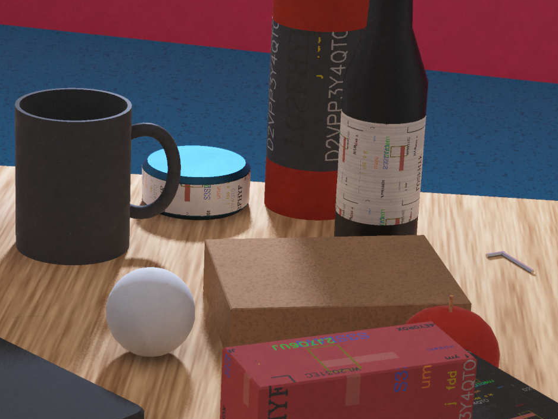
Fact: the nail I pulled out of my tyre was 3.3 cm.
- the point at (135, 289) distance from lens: 111.6 cm
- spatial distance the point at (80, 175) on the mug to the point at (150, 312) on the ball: 18.3 cm
